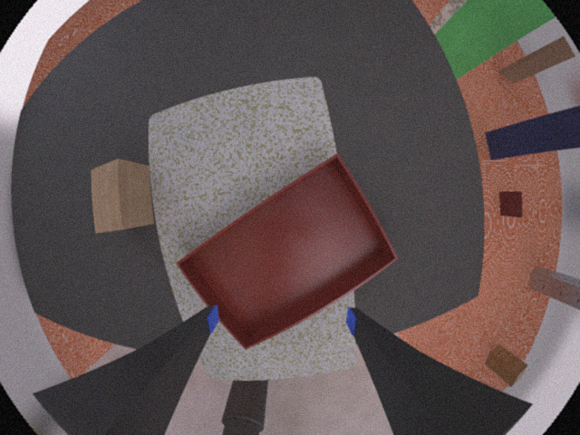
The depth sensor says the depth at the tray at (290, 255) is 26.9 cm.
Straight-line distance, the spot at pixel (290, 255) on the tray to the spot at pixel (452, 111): 37.9 cm.
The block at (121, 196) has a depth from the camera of 19.7 cm.
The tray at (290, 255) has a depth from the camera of 26.9 cm.
